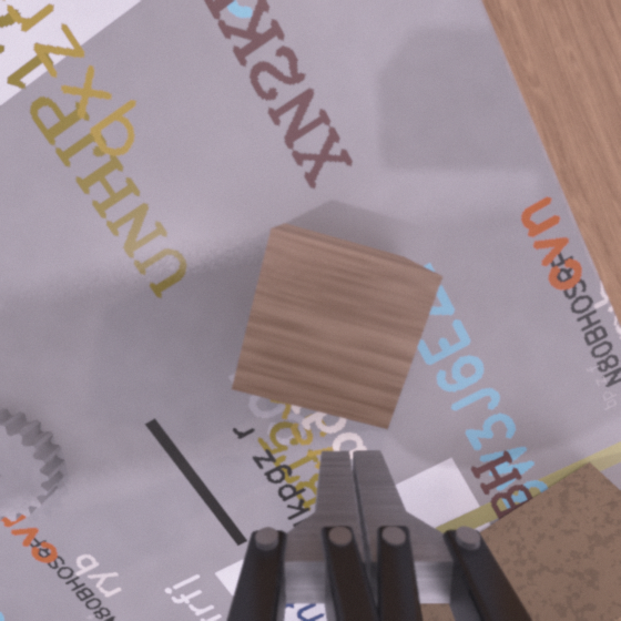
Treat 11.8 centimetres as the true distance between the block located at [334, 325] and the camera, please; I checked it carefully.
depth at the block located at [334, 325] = 11.8 centimetres.
